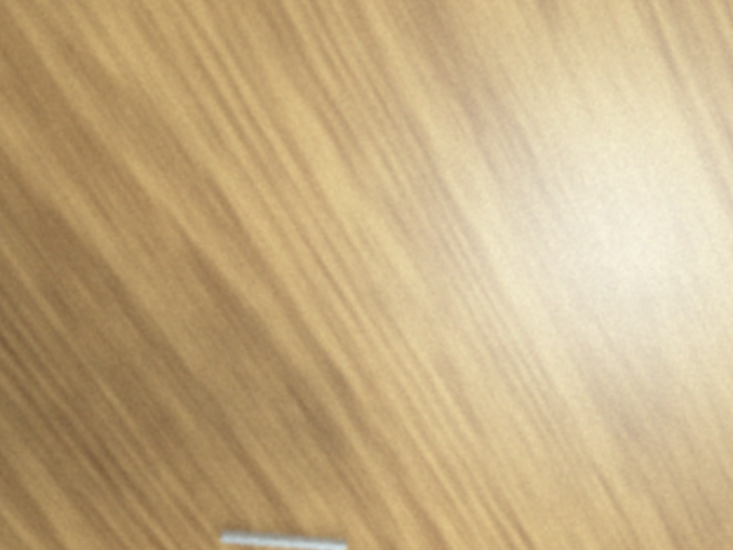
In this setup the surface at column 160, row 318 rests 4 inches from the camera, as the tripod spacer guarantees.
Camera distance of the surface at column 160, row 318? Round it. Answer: 4 inches.
